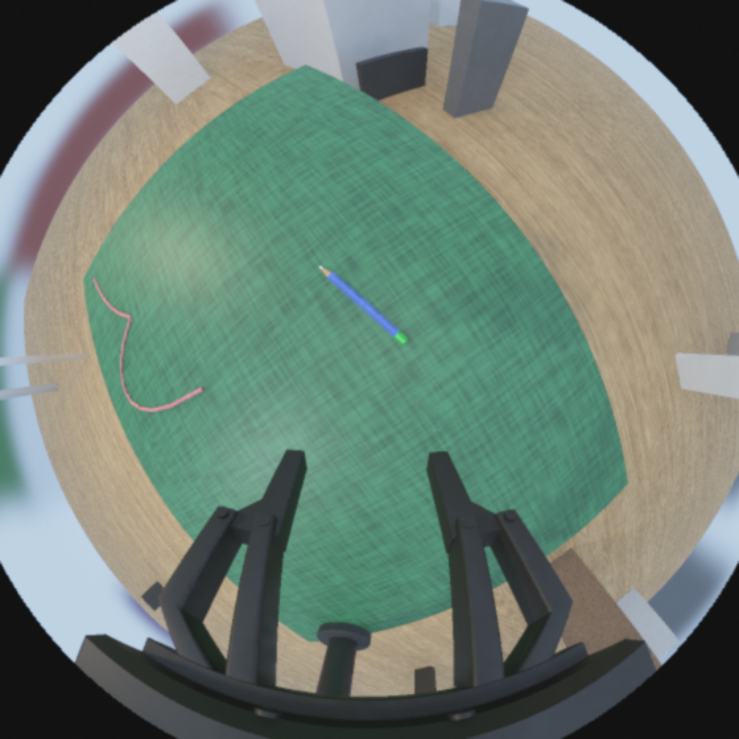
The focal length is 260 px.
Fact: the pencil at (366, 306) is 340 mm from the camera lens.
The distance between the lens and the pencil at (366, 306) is 340 mm.
